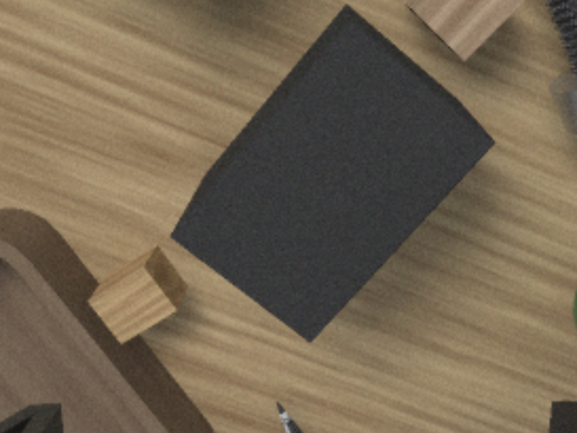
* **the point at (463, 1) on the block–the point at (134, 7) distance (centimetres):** 12
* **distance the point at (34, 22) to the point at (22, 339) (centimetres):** 12.9
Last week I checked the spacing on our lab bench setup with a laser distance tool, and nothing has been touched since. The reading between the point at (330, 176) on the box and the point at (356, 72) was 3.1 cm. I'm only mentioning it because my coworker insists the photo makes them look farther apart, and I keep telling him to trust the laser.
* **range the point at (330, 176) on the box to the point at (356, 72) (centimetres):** 3.1
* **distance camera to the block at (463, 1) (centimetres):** 24.2
